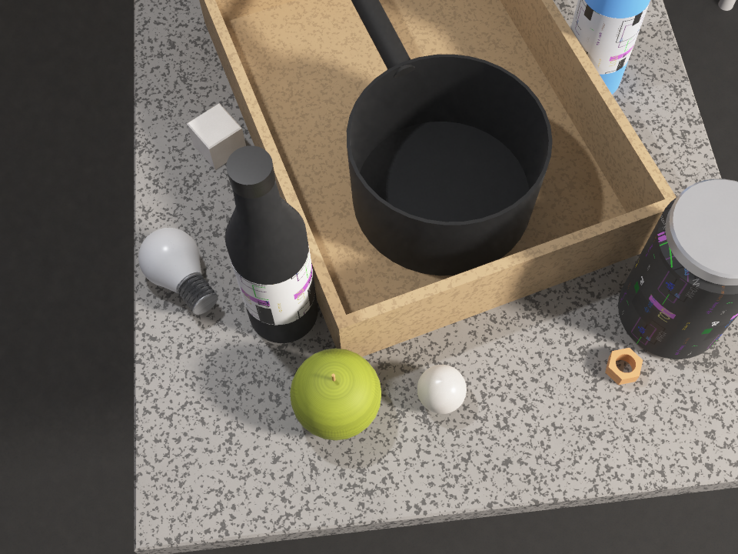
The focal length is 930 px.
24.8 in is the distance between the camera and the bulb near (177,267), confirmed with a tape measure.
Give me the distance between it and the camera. It's 24.8 in away.
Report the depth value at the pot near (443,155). Depth: 27.6 in.
